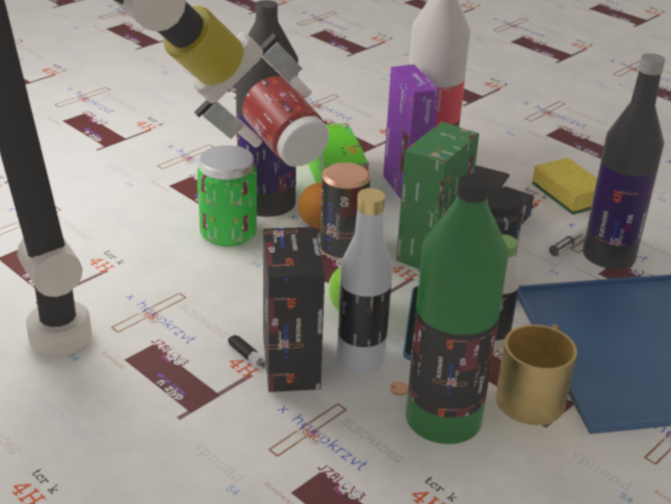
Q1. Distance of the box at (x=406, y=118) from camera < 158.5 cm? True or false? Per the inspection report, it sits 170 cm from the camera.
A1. false

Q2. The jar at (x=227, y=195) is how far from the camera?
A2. 158.4 cm

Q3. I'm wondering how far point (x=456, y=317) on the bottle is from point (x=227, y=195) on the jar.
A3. 53.1 cm

